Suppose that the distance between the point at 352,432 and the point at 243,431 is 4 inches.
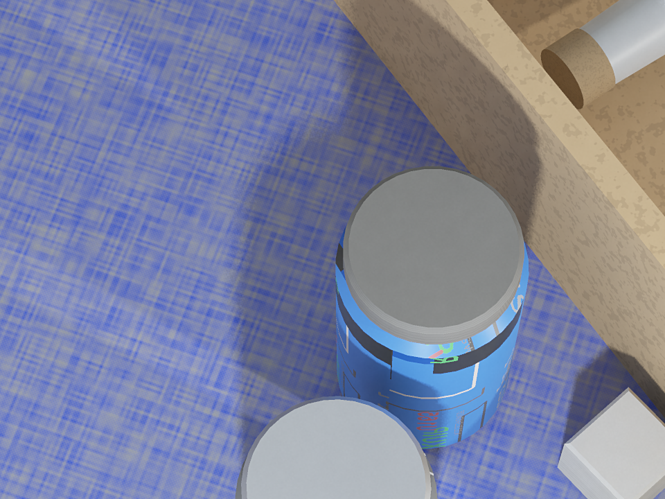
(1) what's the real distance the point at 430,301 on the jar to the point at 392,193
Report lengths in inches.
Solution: approx. 1.4 inches
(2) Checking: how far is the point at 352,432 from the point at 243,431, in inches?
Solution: 4 inches
